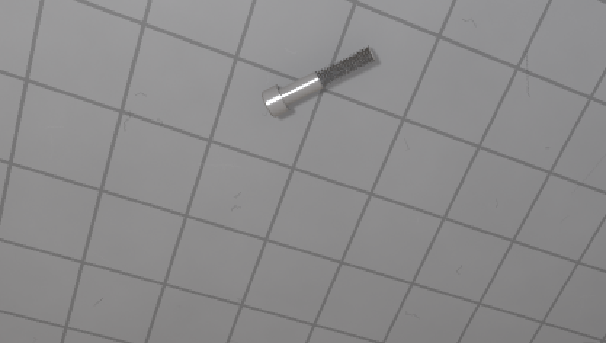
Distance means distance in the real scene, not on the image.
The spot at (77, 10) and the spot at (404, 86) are 18 cm apart.
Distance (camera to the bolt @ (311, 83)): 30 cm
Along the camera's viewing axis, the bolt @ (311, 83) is 30 cm out.
